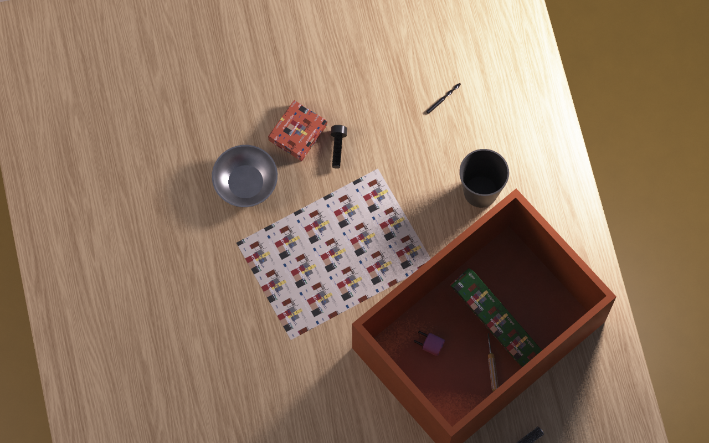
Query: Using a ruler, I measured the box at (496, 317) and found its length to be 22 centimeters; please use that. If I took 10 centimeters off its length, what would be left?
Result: 12 centimeters
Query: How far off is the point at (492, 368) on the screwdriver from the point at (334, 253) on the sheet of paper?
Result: 40 centimeters
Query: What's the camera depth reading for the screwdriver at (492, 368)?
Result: 409 centimeters
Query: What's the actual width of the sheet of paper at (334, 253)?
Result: 23 centimeters
